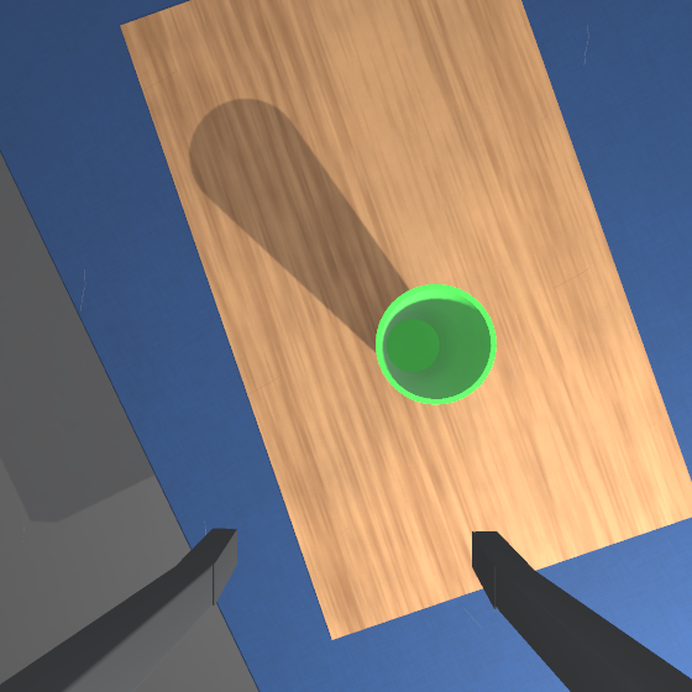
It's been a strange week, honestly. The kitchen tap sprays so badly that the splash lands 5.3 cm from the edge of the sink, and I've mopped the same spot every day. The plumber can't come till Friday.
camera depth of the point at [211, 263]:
37 cm
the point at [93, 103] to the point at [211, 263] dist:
16 cm
